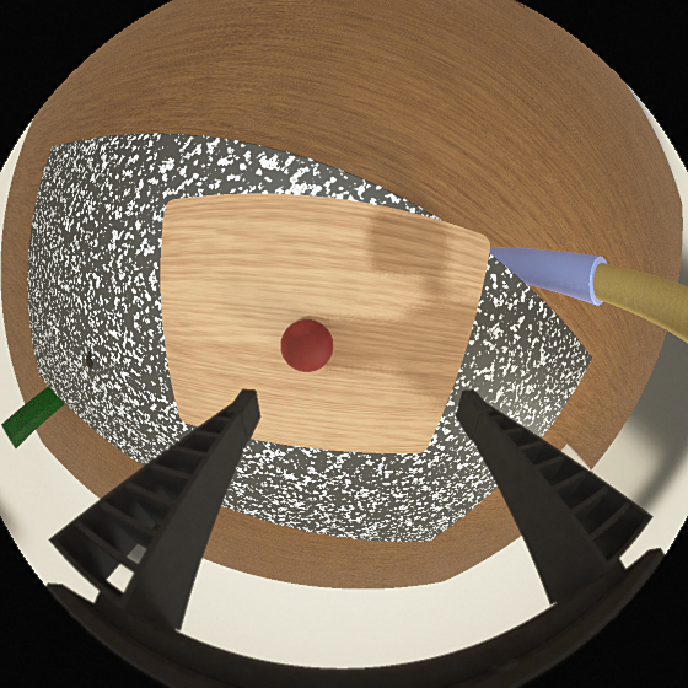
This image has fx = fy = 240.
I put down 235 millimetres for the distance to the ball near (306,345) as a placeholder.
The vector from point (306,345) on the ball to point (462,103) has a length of 1302 millimetres.
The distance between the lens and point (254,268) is 249 millimetres.
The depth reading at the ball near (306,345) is 225 millimetres.
